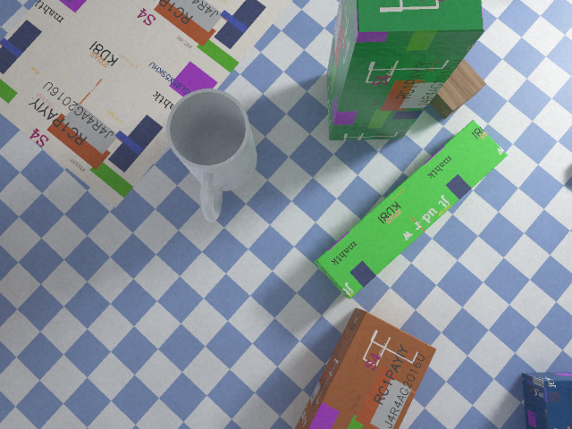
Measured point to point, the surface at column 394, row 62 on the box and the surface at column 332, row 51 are 13.5 centimeters apart.
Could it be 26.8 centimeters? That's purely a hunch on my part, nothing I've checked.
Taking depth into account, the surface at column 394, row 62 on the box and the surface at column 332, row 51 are 13.5 centimeters apart.
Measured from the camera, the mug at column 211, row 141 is 49.6 centimeters away.
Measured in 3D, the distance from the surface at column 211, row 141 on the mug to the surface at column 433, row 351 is 28.3 centimeters.
